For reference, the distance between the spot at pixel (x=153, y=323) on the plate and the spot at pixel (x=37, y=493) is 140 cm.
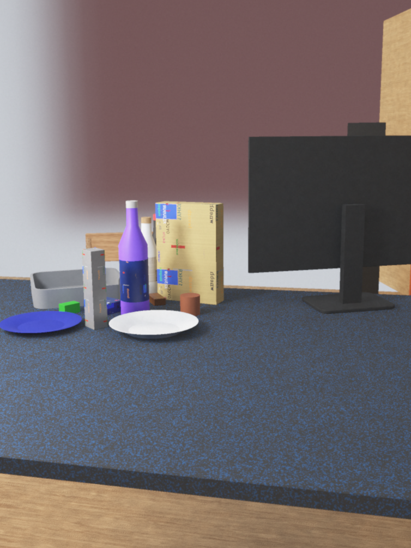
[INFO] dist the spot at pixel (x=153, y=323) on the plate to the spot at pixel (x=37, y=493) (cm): 140
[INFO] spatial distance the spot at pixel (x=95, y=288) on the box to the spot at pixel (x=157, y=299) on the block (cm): 28
